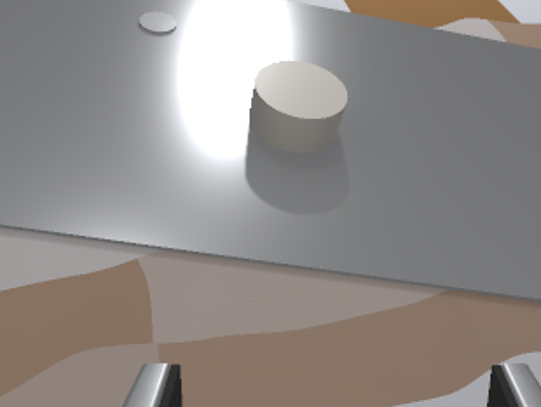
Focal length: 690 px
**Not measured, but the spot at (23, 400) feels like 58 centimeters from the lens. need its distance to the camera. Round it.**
~29 centimeters

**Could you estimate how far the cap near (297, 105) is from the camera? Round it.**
~40 centimeters

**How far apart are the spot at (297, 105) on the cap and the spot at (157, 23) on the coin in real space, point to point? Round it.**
~14 centimeters

